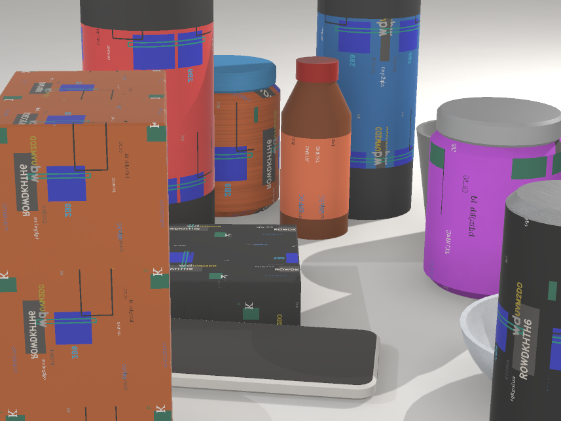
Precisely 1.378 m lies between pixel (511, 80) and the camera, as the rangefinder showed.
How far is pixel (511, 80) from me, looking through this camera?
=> 1.378 m.
